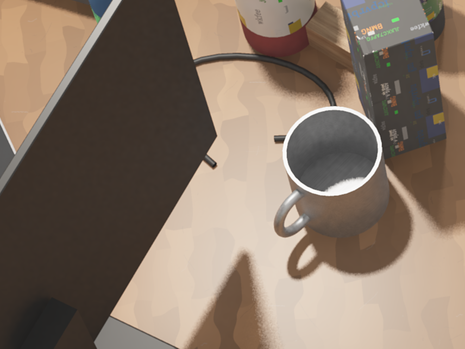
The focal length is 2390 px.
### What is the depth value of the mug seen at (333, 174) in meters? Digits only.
2.27

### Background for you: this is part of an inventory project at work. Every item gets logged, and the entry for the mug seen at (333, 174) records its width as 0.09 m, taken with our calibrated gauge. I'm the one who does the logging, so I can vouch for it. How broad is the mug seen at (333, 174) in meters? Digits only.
0.09

